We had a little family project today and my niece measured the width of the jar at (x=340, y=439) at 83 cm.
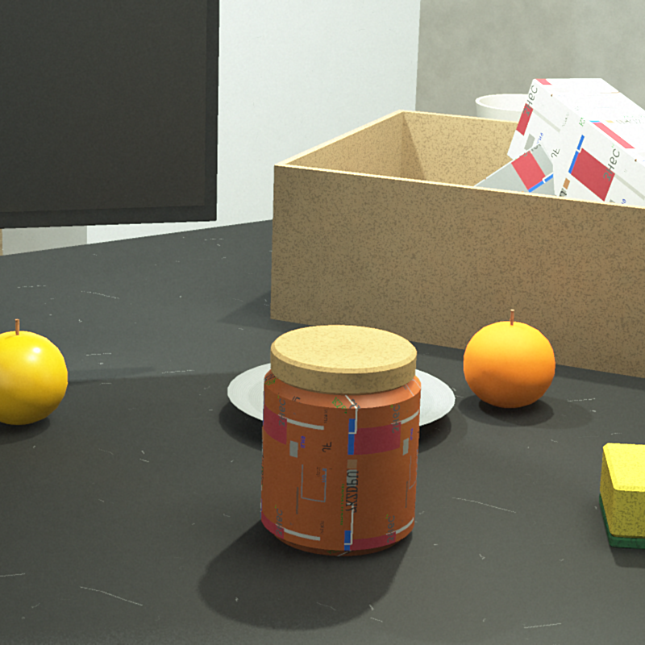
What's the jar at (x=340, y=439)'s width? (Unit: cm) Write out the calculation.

83 cm can't be right, so I'll go by the picture.
Distance from the camera ≈ 94.3 cm
Edges: (262, 437), (418, 443)
Apparent size = √((418 - 262)² + (443 - 437)²) = 156 px
Focal length ≈ 1770 px
True size = distance from the camera · apparent size / focal length = 94.3 · 156 / 1770 = 8.3 cm
